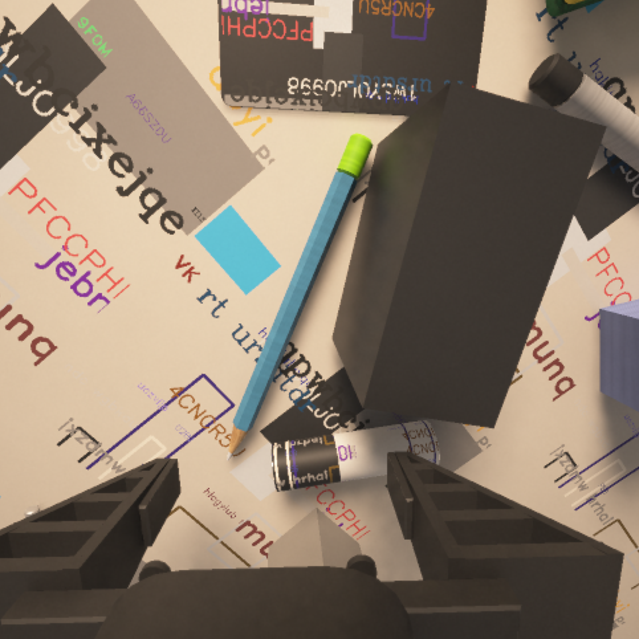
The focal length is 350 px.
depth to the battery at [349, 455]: 136 mm
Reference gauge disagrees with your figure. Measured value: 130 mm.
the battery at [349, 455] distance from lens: 130 mm
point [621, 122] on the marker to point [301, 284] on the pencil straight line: 114 mm
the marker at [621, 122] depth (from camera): 115 mm
